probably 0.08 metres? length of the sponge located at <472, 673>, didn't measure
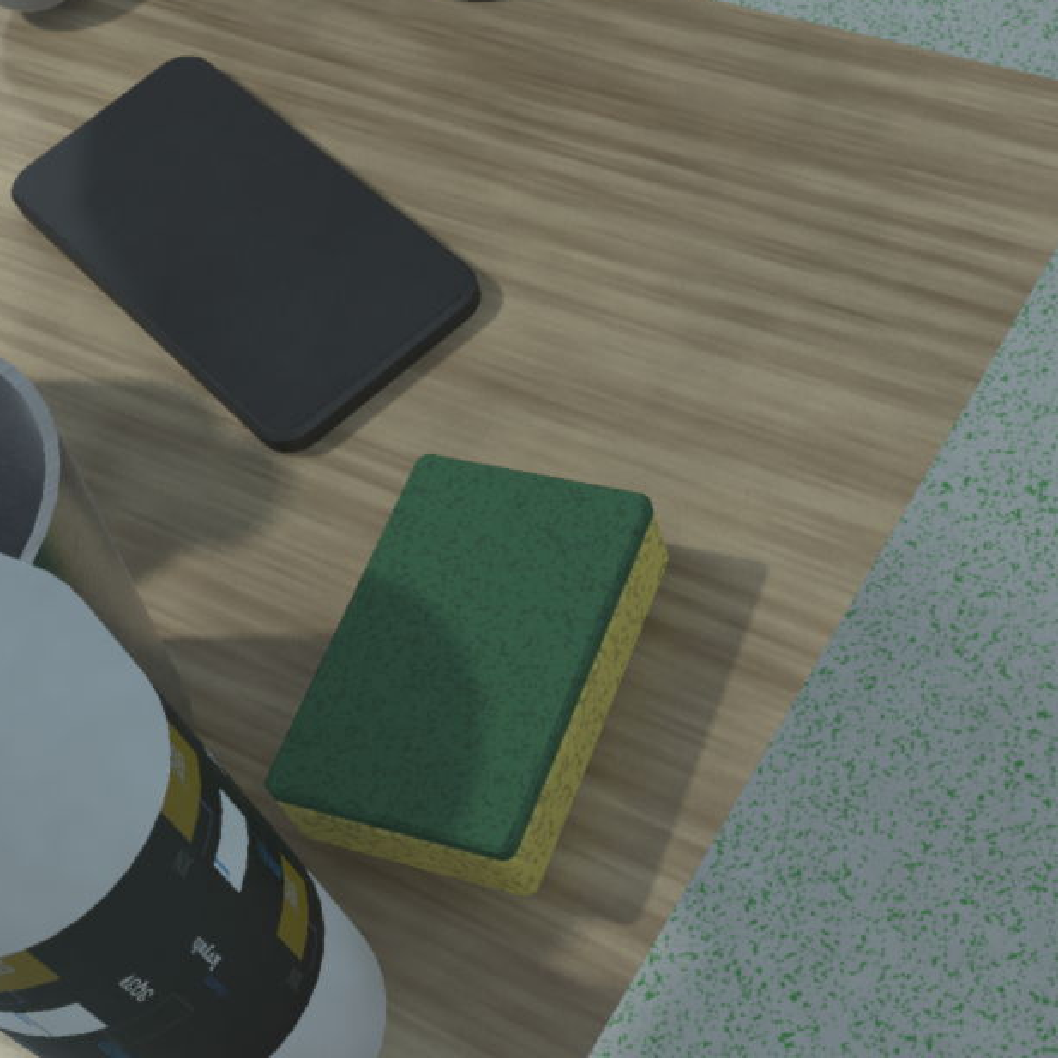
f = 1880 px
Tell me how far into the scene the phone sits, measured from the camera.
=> 0.506 metres.
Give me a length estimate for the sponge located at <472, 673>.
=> 0.093 metres.
